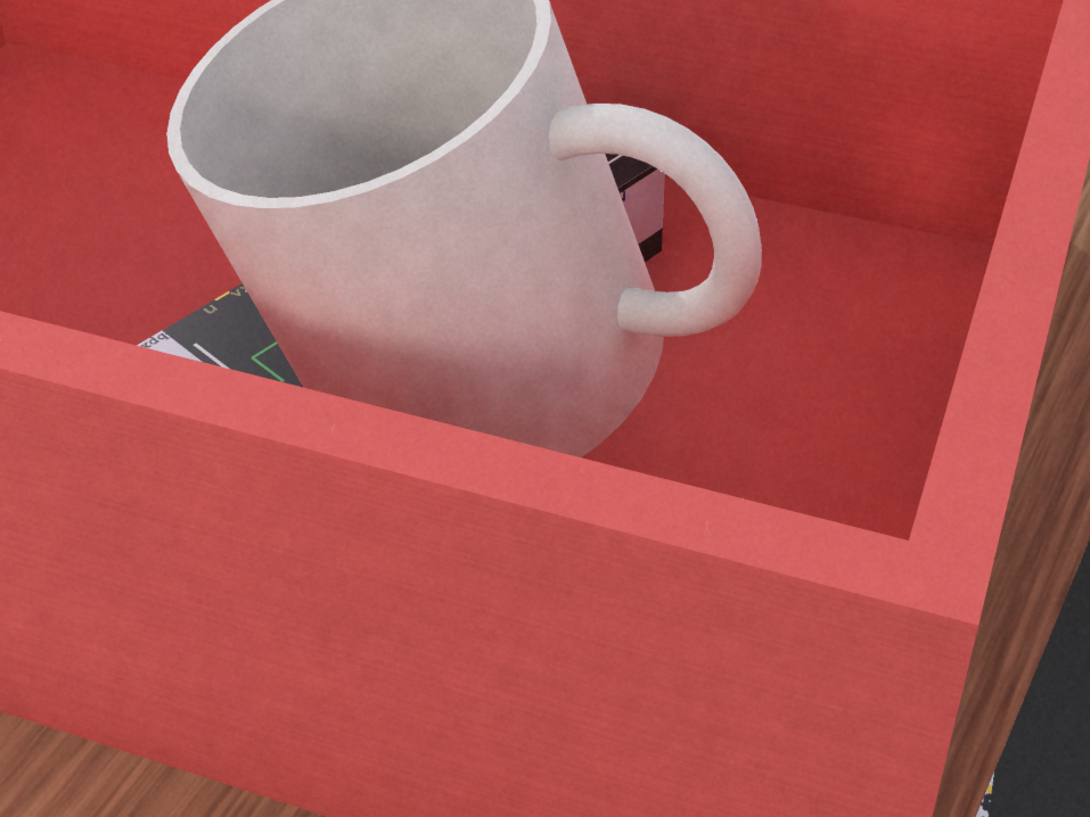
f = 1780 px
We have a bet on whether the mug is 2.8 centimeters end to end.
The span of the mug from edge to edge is 8.7 centimeters.
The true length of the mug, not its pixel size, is 12.3 centimeters.
